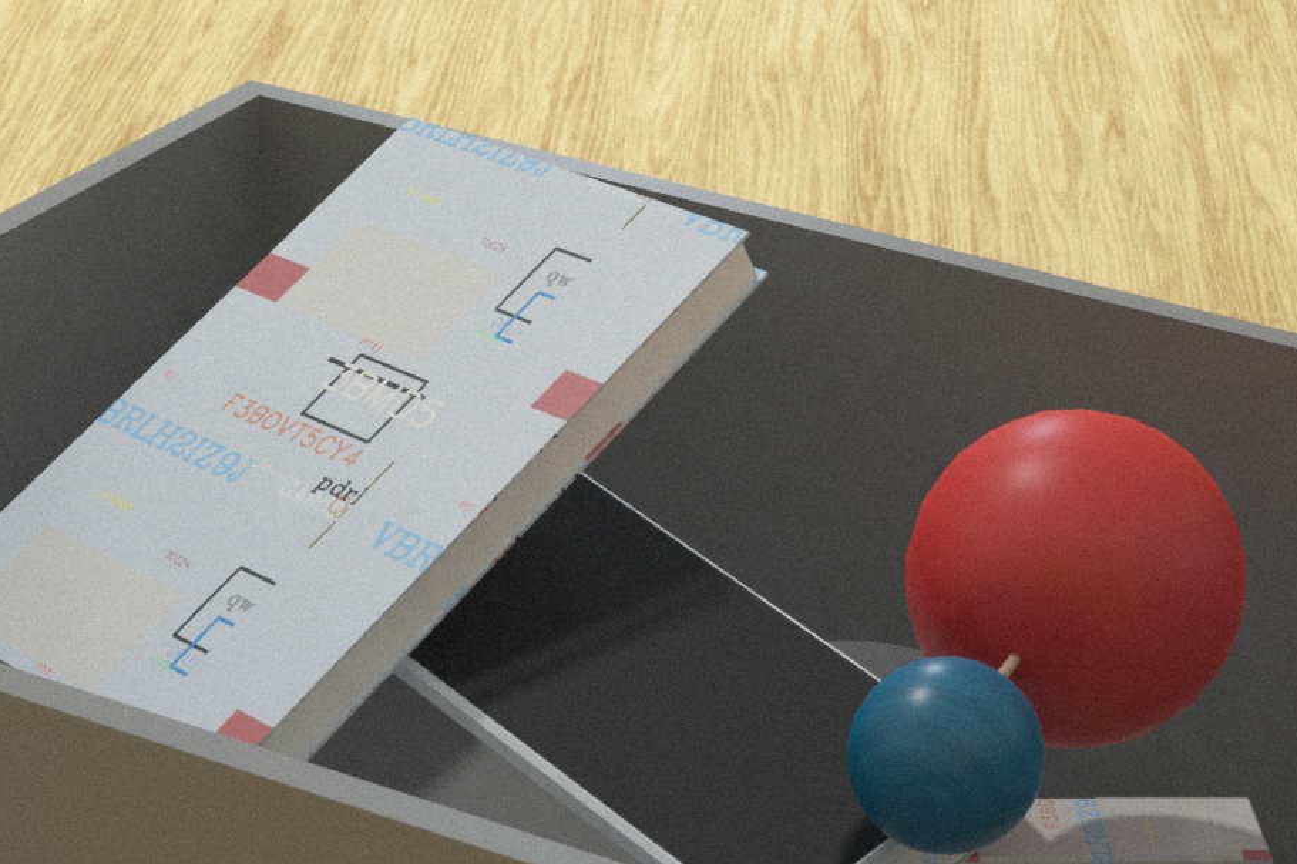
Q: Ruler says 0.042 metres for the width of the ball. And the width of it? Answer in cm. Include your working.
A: True size: about 4.2 cm (your figure)
So the width is 4.2 cm.
